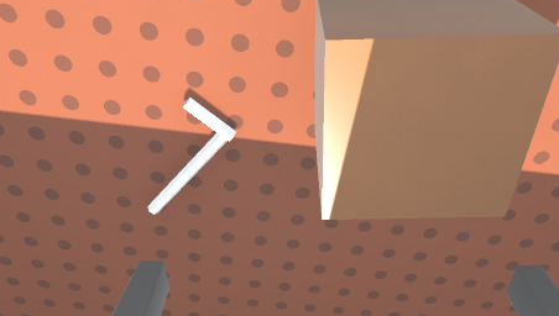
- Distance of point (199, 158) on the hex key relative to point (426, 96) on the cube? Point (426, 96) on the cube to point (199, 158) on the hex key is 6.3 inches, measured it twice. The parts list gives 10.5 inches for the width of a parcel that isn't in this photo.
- 6.3 inches
